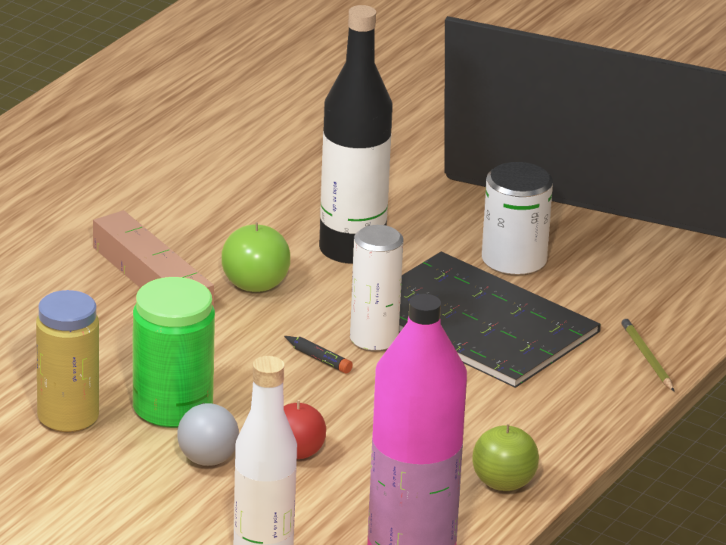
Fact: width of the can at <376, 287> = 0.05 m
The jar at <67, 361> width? 0.06 m
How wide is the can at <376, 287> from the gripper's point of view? No need to estimate: it's 0.05 m.
